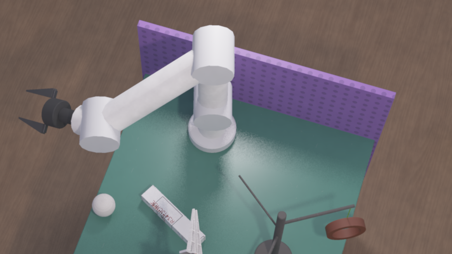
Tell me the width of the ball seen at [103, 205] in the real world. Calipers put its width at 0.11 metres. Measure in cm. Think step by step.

Actual size = 11.0 cm (from the question)
So the width is 11.0 cm.
